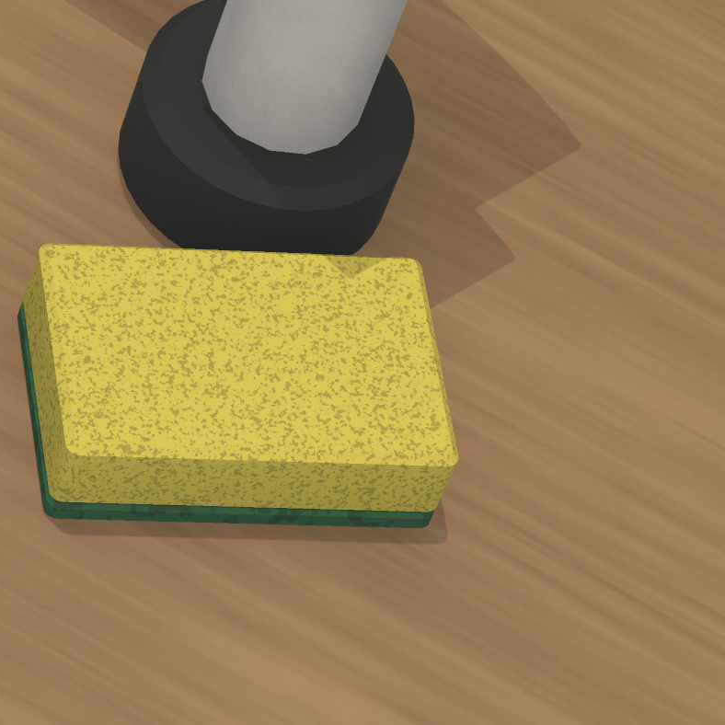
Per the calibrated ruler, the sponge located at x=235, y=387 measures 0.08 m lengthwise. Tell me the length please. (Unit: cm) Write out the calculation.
True size ≈ 8.0 cm (your figure)
So the length is 8.0 cm.
